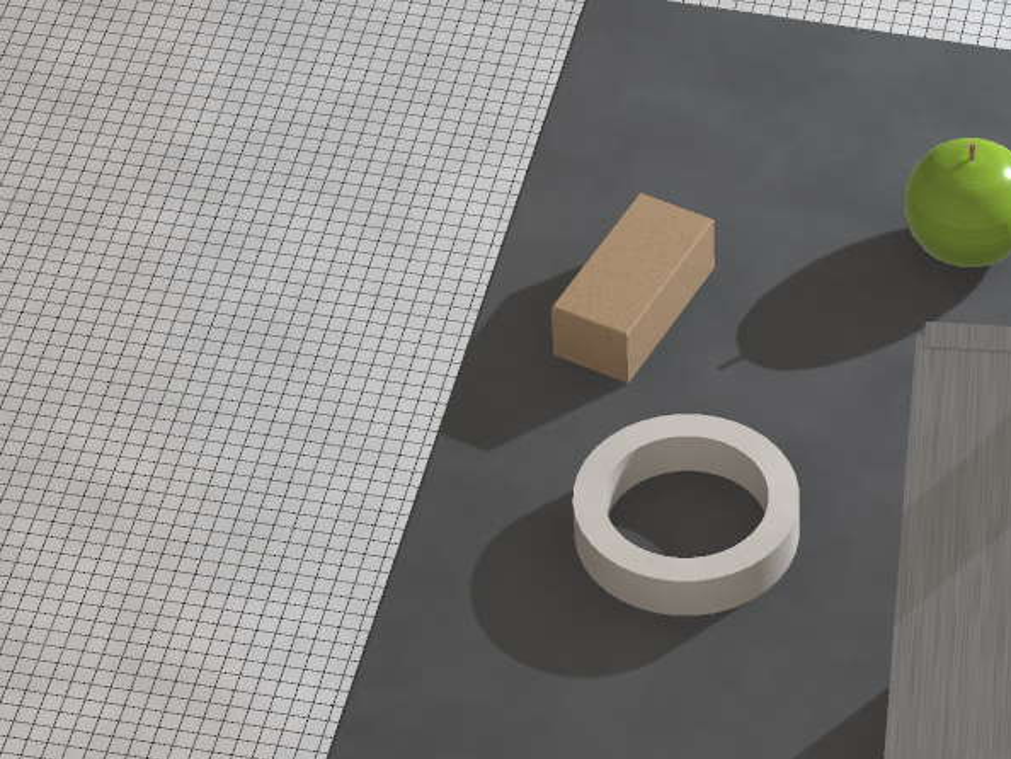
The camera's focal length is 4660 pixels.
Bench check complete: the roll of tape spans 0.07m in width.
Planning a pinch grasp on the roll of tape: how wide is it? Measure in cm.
7 centimeters
